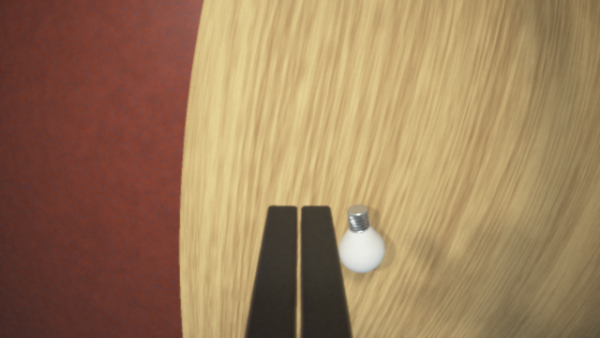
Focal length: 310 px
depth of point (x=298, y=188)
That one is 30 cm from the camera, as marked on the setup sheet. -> 30 cm.
